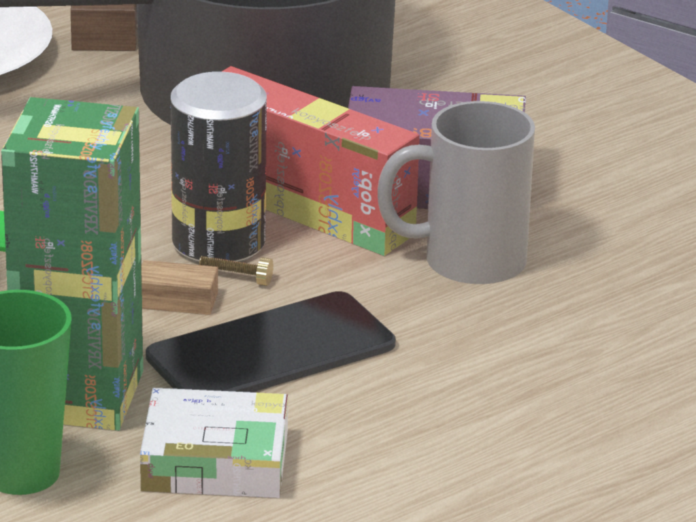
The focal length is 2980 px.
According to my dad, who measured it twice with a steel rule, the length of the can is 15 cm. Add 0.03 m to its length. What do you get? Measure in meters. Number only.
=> 0.18
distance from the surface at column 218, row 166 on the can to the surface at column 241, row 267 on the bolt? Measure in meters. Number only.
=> 0.09
